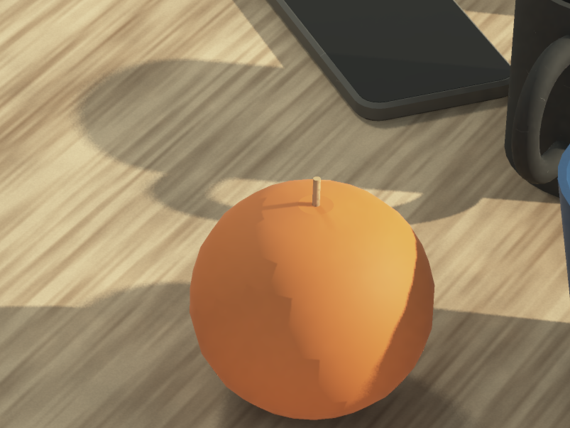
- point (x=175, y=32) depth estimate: 132 centimetres.
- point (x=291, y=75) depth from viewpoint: 129.5 centimetres.
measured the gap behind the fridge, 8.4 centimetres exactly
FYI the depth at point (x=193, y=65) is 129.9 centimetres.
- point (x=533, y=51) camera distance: 120.7 centimetres.
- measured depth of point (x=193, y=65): 129.9 centimetres.
